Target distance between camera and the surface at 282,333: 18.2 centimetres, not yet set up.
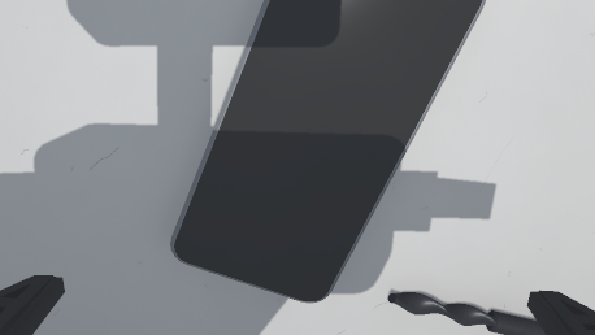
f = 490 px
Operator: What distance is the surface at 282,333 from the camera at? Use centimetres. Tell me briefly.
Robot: About 24.1 centimetres.
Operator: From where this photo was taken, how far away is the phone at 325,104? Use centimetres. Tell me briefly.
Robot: Roughly 18.9 centimetres from the viewpoint.
